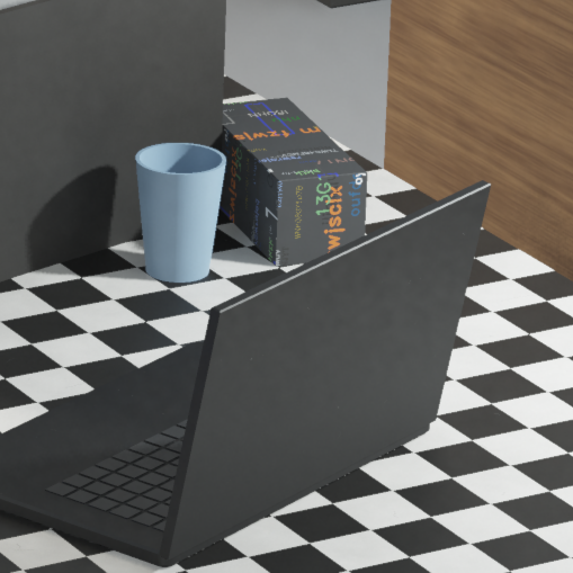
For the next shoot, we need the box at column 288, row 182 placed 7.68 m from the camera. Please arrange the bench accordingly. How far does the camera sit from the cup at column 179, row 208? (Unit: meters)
4.17 m
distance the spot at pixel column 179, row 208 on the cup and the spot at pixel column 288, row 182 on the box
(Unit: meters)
0.1 m
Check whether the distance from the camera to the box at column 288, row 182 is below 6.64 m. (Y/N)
Y
